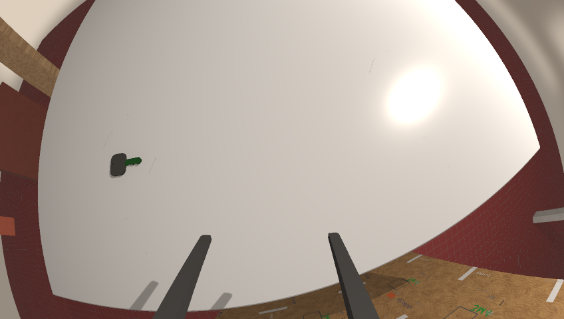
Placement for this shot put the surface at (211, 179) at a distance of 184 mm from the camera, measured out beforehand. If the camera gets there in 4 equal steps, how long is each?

46 mm.

